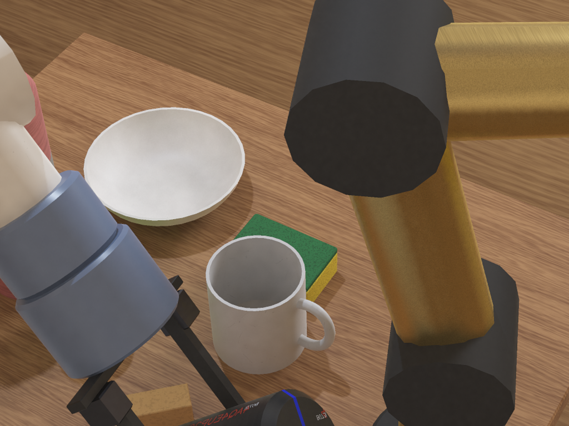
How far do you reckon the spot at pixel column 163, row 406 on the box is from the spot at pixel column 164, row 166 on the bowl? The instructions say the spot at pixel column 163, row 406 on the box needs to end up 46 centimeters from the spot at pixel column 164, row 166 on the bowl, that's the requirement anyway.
~33.7 centimeters
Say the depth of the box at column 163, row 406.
~115.2 centimeters
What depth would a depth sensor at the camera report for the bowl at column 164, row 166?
~140.1 centimeters
